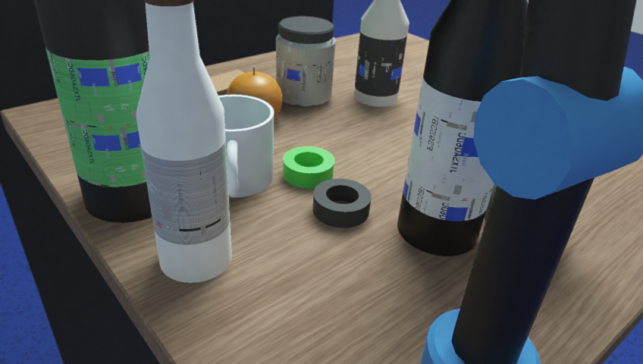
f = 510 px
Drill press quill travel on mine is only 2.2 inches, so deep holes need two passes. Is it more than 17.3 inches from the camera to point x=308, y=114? yes
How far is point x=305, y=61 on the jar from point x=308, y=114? A straight line from point x=305, y=61 on the jar to point x=308, y=114 would be 2.8 inches long.
